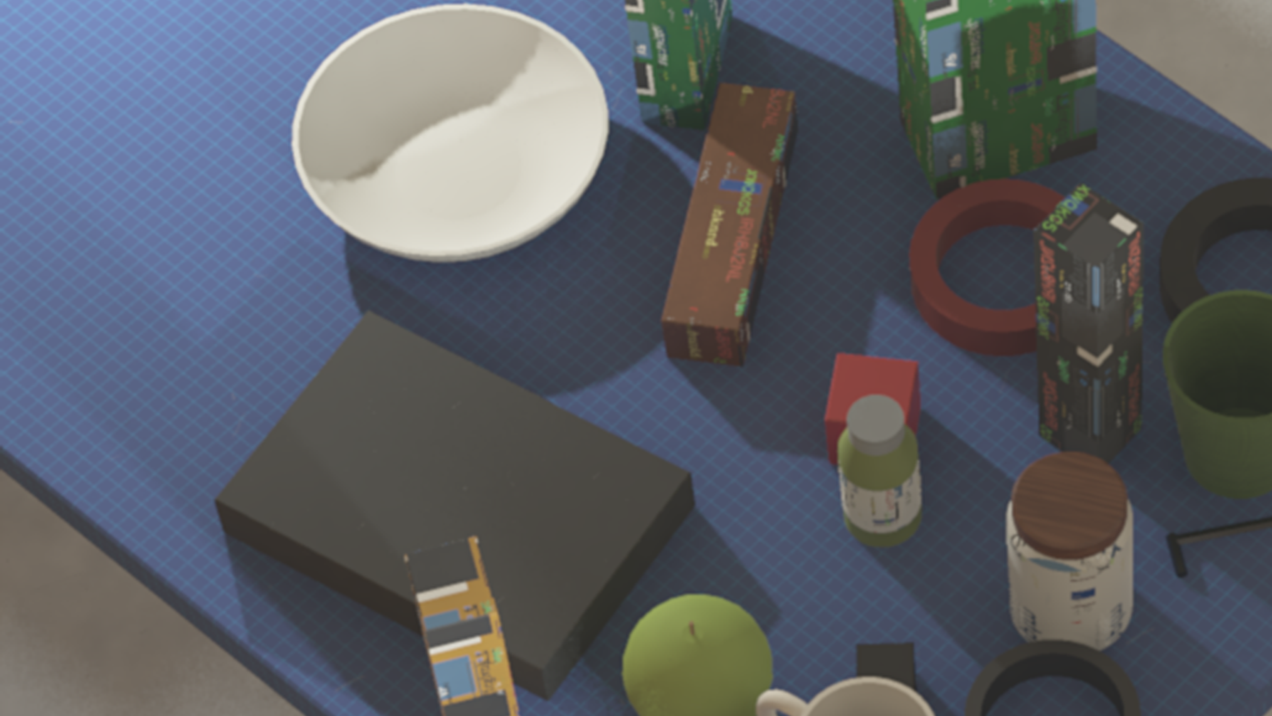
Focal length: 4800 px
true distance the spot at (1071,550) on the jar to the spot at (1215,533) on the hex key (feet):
0.5
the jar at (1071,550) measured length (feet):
0.3
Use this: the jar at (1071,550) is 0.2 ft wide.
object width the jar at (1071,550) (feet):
0.2
